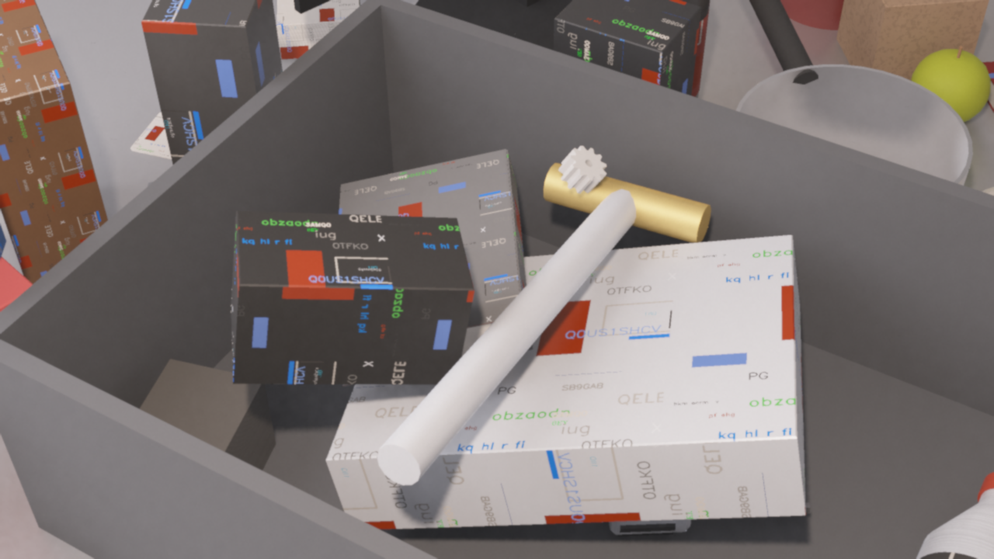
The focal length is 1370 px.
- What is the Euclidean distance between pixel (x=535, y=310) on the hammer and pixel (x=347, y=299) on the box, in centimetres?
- around 11.6 centimeters
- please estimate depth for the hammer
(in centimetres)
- around 78.7 centimeters
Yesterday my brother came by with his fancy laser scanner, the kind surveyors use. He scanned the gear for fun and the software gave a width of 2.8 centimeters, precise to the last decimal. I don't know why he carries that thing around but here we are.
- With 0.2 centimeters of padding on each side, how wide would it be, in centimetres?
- 3.2 centimeters
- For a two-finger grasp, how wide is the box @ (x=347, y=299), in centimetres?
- around 13.3 centimeters
